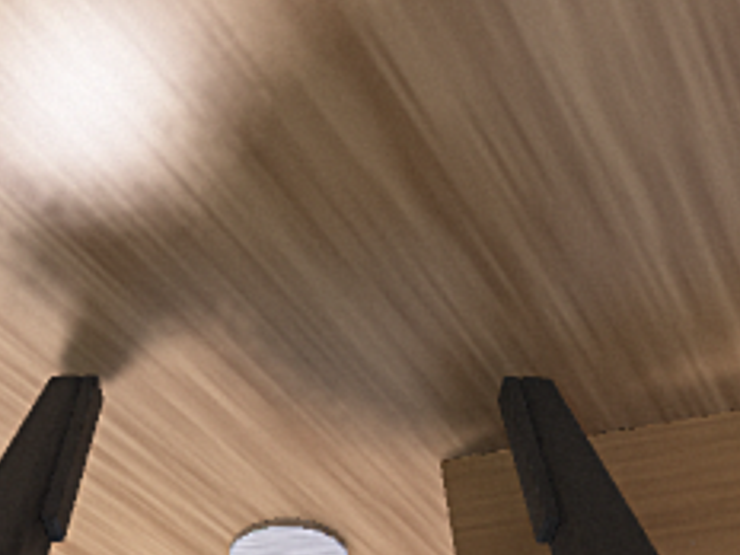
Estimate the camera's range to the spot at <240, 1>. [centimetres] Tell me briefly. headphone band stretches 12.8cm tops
Measured from the camera, the spot at <240, 1> is 8.3cm away.
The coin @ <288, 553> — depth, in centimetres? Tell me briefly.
The distance between the lens and the coin @ <288, 553> is 15.8cm.
